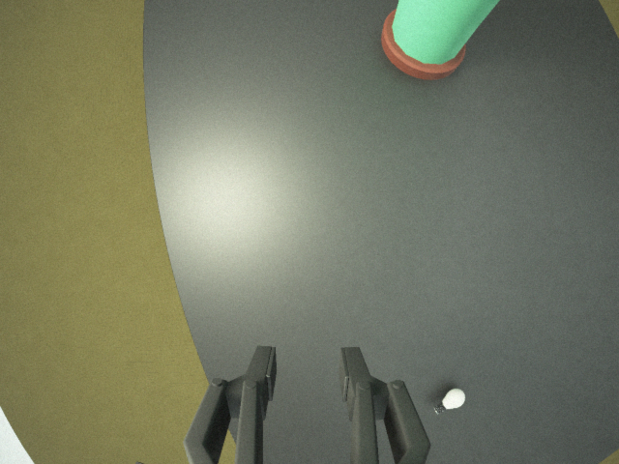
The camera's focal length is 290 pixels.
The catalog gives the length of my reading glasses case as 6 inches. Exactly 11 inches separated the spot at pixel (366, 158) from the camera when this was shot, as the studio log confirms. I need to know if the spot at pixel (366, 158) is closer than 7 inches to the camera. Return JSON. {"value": false}
